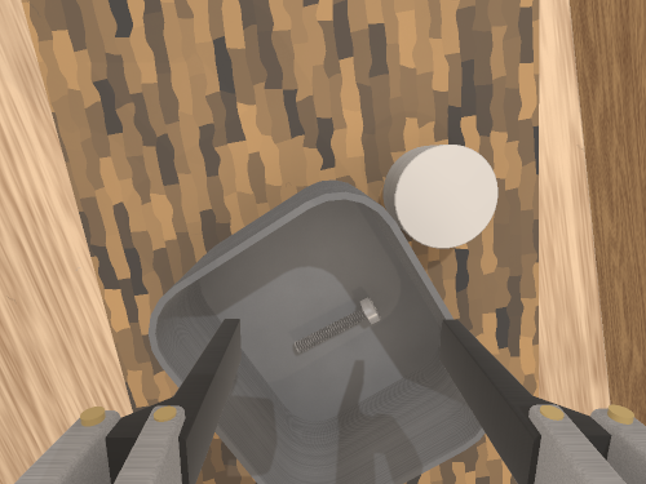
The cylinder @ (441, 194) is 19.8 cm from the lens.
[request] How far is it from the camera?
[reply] 19.8 cm.
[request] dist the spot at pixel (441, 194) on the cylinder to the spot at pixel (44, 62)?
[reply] 22 cm.
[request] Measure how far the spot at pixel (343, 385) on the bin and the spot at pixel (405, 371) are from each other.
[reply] 4.1 cm.
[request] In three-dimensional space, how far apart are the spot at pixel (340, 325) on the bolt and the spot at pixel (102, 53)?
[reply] 19.9 cm.
